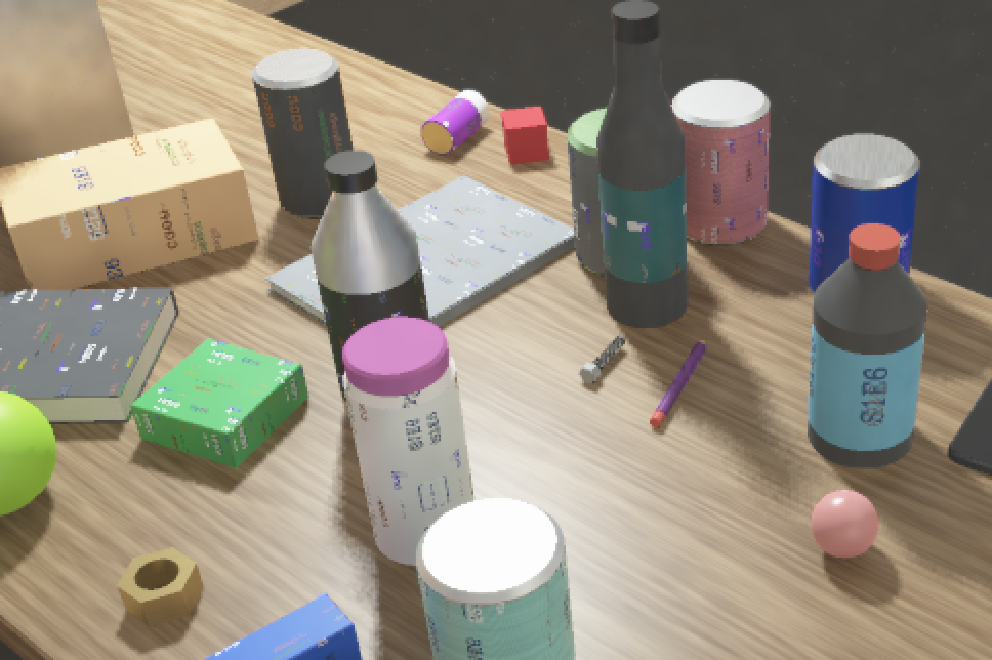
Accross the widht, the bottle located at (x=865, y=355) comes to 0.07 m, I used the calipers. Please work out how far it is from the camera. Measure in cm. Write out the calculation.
True size ≈ 7.0 cm (from the question)
Endpoints: (812, 341), (921, 350)
Apparent size = √((921 - 812)² + (350 - 341)²) = 109 px
Focal length ≈ 1450 px
Distance = focal length · true size / apparent size = 1450 · 7.0 / 109 = 93.1 cm
